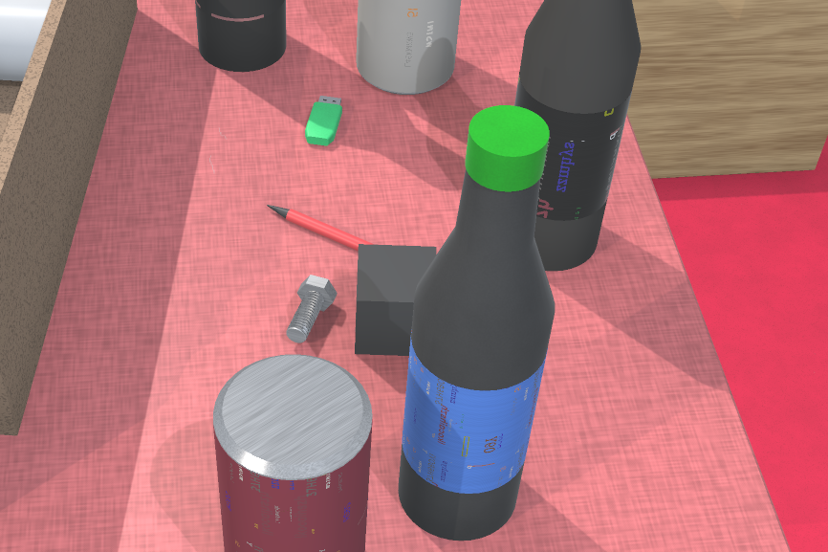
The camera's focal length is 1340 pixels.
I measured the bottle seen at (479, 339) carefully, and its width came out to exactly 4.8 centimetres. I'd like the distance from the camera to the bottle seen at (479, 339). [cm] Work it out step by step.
Actual span ≈ 4.8 cm (your figure)
Endpoints: (413, 316), (551, 329)
Apparent span = √((551 - 413)² + (329 - 316)²) = 139 px
Depth = focal length · actual span / apparent span = 1340 · 4.8 / 139 = 46.3 cm
